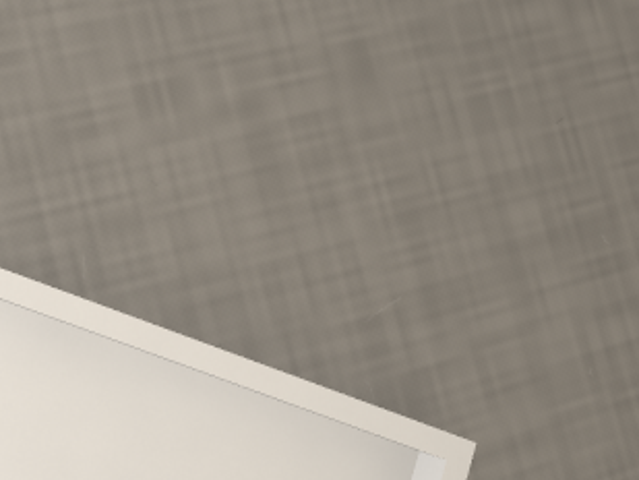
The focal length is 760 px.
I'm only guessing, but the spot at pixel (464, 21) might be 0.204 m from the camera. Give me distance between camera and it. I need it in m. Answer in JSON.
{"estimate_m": 0.206}

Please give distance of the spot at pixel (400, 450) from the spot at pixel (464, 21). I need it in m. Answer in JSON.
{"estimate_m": 0.106}

